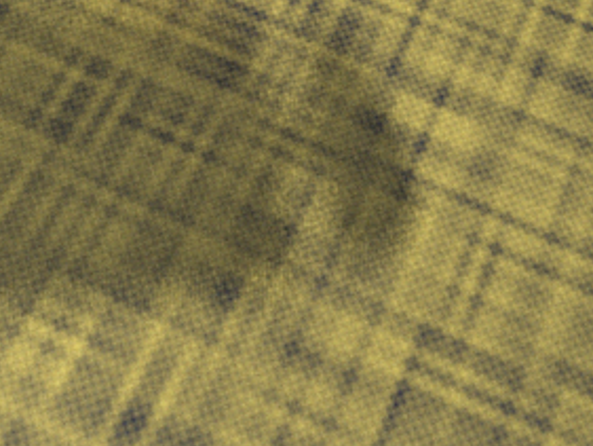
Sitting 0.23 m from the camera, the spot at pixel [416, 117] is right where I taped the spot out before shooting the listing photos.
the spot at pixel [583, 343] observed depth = 0.21 m
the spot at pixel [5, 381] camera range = 0.2 m
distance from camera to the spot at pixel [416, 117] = 0.23 m
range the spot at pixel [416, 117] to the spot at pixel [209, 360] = 0.08 m
